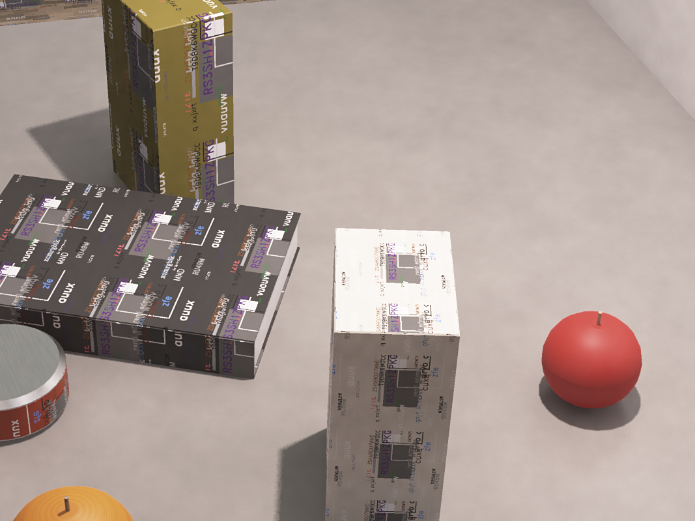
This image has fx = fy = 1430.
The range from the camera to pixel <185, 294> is 1 m.
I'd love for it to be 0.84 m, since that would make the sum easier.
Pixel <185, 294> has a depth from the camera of 1 m.
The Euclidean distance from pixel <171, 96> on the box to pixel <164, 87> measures 0.01 m.
